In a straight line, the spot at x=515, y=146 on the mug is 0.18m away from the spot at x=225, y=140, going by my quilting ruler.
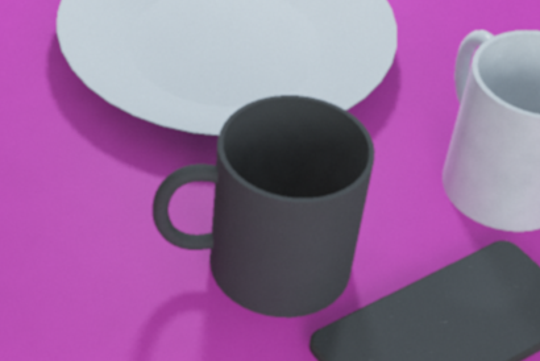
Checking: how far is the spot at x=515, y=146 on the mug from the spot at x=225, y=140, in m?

Based on your figure, 0.18m.

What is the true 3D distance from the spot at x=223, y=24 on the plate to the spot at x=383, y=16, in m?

I get 0.12m.

